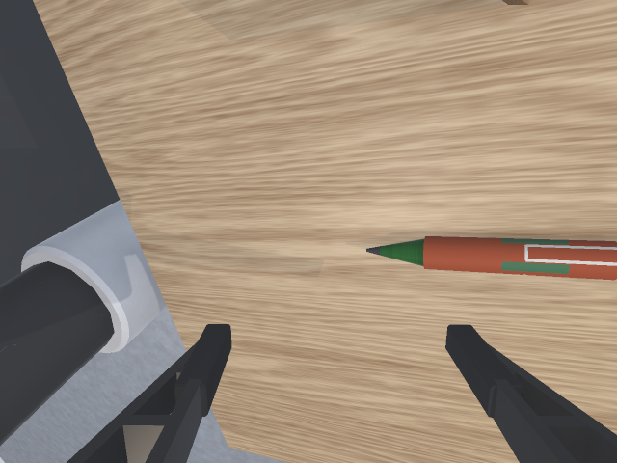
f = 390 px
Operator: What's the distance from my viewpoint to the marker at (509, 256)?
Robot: 5.7 inches
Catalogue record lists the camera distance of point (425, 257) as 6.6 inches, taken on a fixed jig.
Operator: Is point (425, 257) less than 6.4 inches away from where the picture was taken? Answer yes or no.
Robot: no
